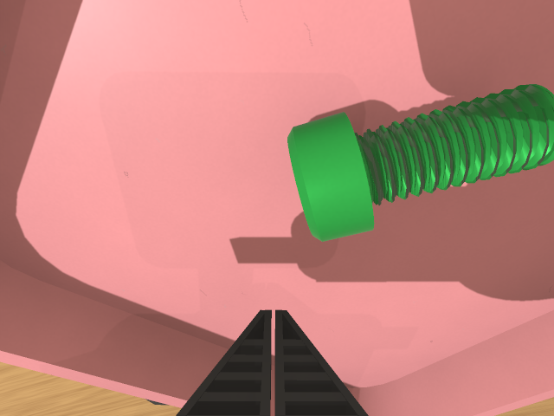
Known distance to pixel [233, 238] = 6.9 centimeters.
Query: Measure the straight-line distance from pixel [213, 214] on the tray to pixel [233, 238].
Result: Roughly 0.8 centimeters
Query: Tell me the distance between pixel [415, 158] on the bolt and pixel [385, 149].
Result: Roughly 0.4 centimeters
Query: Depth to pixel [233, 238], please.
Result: 6.9 centimeters
